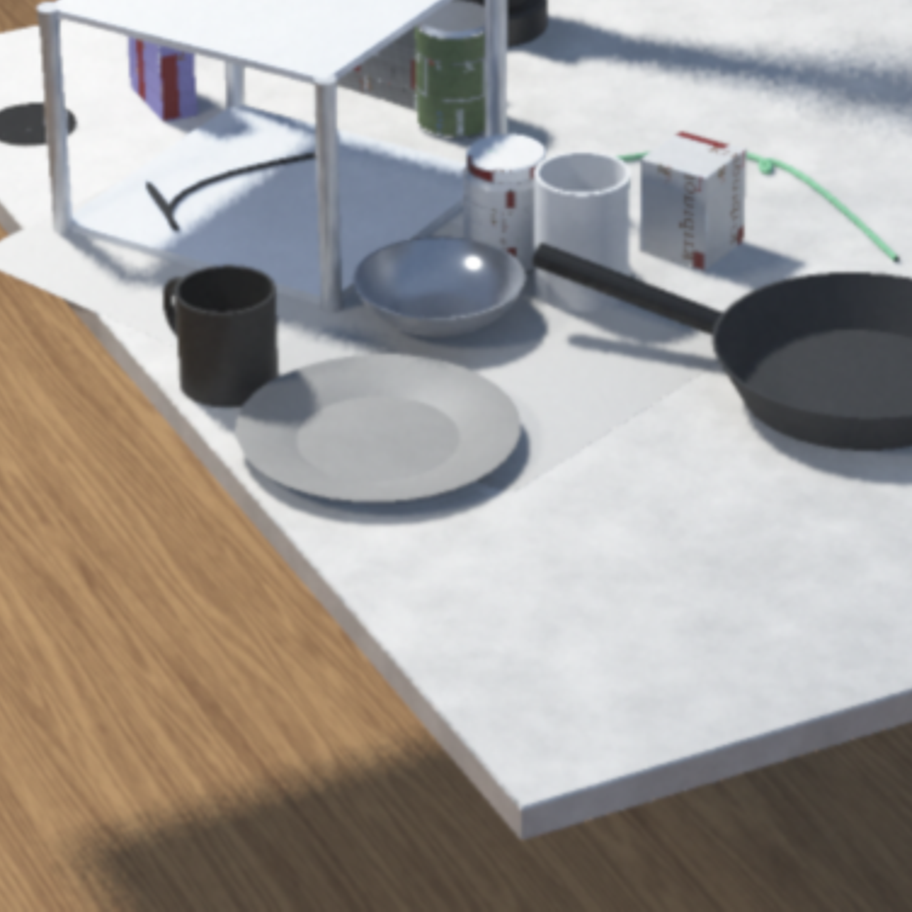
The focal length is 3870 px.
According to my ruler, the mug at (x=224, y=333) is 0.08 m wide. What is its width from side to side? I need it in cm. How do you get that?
Physical size ~ 8.0 cm (your figure)
Answer: 8.0 cm
